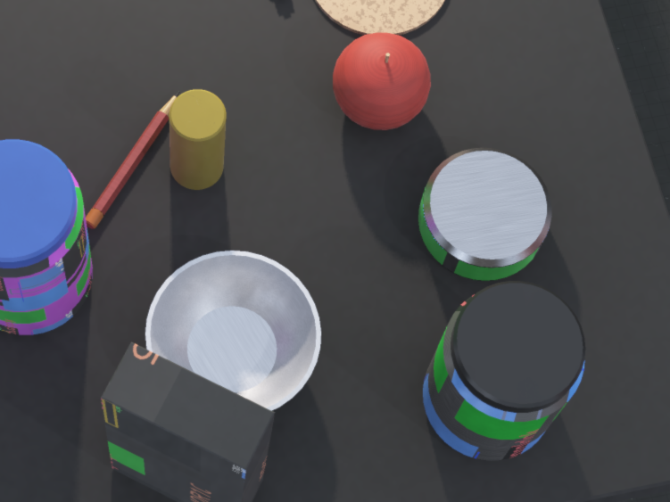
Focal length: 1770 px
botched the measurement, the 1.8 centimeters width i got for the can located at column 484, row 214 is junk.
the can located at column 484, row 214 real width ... 8.3 centimeters
